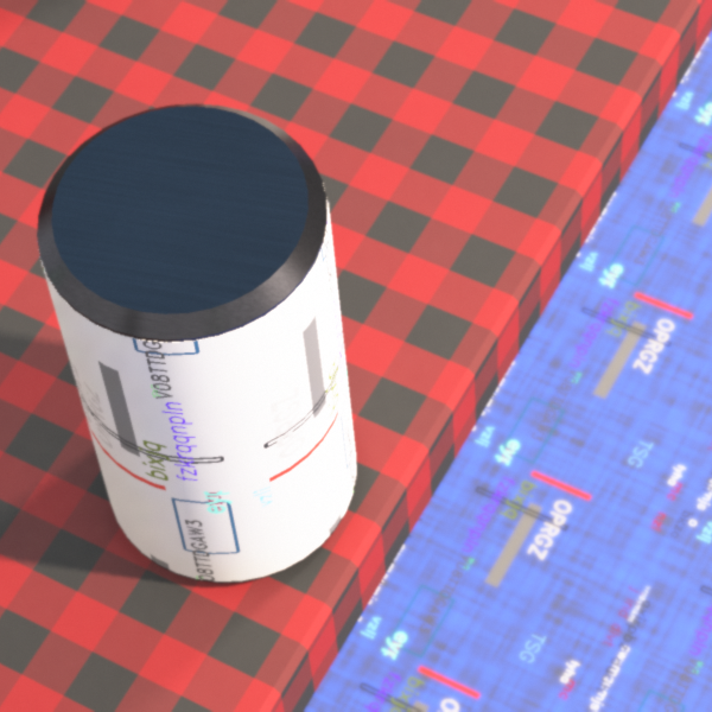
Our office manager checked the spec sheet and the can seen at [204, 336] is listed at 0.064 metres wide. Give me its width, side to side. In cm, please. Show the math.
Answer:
Physical span ≈ 6.4 cm (as stated)
So the width is 6.4 cm.
